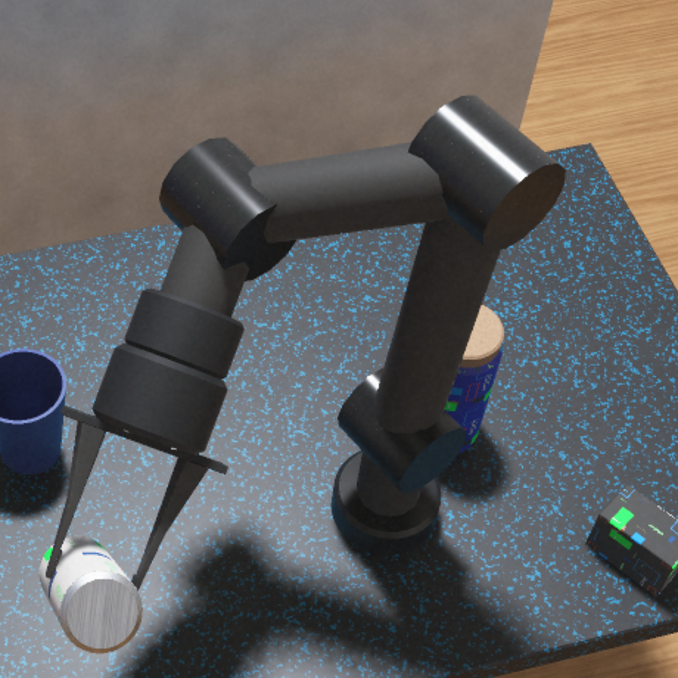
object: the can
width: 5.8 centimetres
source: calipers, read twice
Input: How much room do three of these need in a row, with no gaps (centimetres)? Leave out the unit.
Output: 17.4
